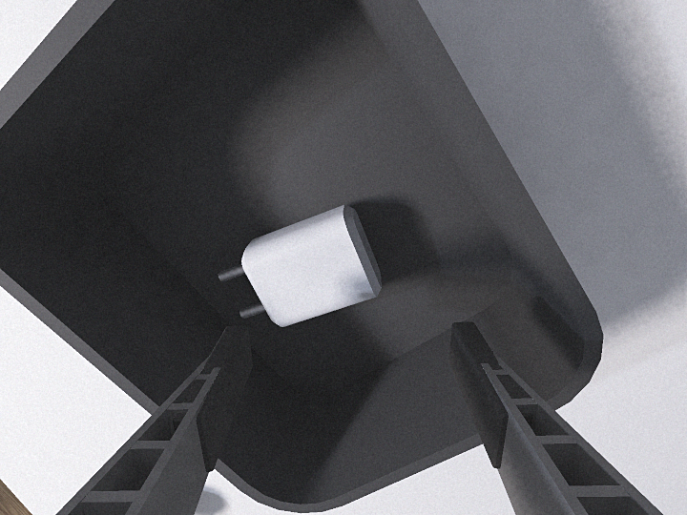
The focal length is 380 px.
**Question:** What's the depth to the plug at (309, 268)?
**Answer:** approx. 14.2 cm

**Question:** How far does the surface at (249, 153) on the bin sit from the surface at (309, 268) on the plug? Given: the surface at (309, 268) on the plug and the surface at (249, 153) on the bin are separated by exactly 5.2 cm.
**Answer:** 5.2 cm

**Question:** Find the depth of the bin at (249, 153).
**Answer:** approx. 15 cm

